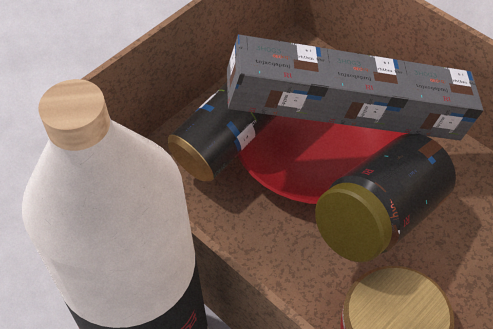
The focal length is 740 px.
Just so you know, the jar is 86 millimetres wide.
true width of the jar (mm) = 86
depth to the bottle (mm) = 497
